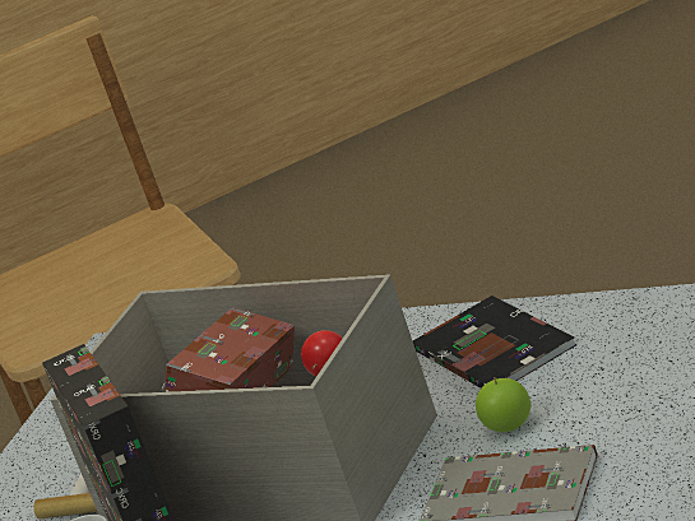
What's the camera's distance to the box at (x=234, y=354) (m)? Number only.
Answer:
2.9
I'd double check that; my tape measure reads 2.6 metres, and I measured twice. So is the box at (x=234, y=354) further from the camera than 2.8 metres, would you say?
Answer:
no
